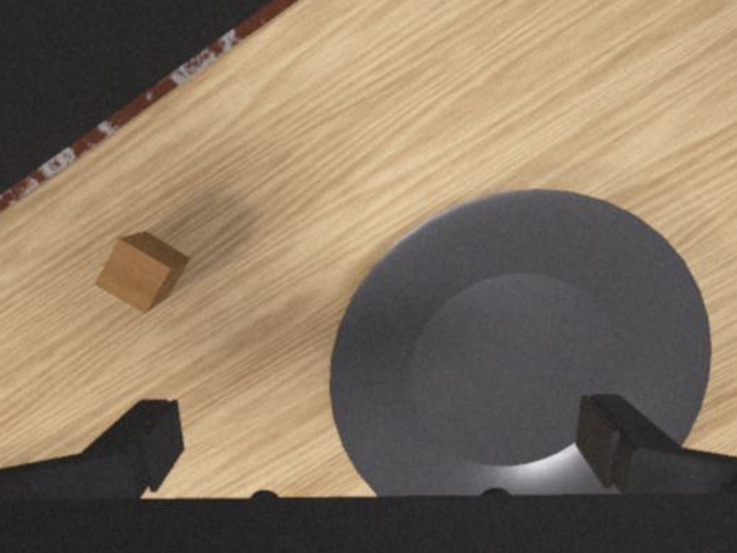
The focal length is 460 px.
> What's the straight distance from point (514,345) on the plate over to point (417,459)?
3.3 inches
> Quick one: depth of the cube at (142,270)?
8.2 inches
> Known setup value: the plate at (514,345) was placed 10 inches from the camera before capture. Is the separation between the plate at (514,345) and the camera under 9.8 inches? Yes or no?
no
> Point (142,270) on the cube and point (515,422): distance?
8.6 inches
